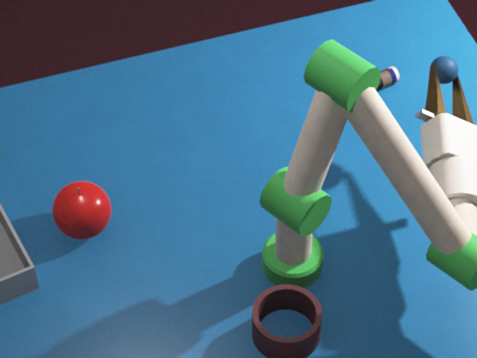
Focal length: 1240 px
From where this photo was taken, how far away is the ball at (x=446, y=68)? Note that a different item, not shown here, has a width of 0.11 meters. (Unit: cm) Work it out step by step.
True size ≈ 2.9 cm
Endpoints: (437, 73), (456, 63)
Size in pixels = √((456 - 437)² + (73 - 63)²) = 21 px
Distance = focal length · true size / size in pixels = 1240 · 2.9 / 21 = 171.2 cm
